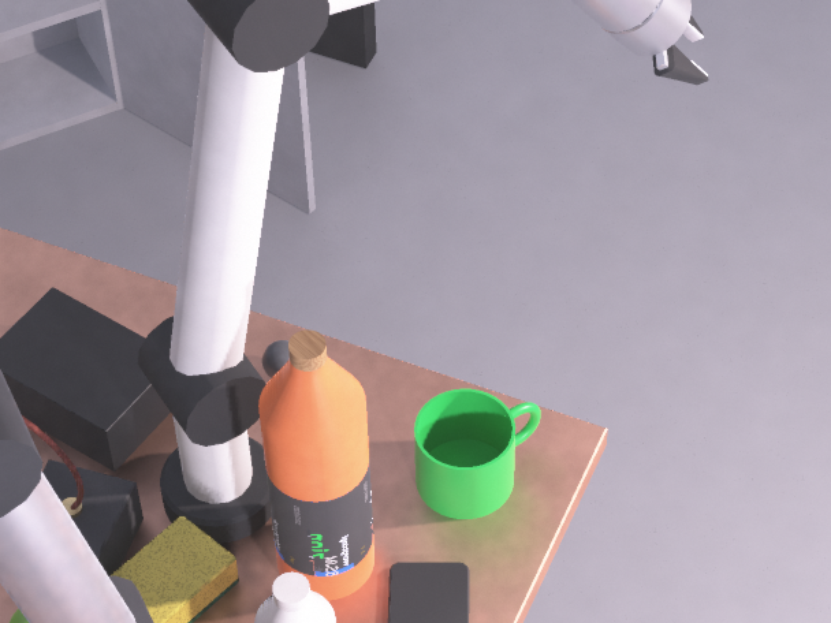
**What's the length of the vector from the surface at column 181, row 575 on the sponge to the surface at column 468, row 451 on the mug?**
1 foot.

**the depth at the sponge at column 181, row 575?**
6.5 feet.

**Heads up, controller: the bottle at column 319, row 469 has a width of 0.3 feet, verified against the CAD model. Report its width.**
0.3 feet.

